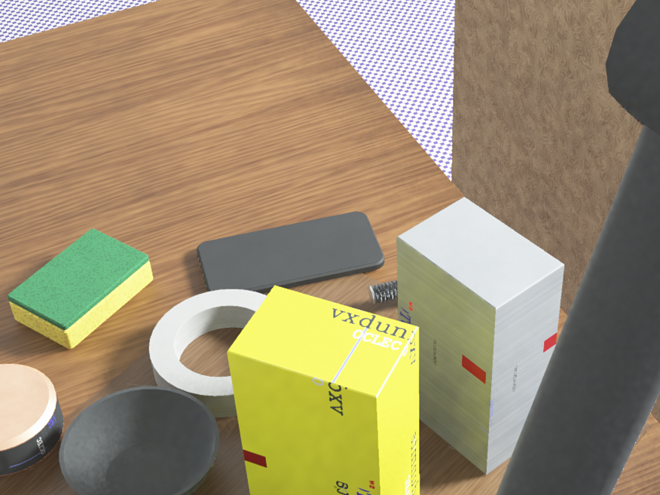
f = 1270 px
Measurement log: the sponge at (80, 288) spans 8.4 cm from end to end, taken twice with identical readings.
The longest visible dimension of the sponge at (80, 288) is 8.4 cm.
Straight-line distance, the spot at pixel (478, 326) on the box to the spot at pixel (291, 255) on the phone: 23.5 cm.
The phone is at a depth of 85.7 cm.
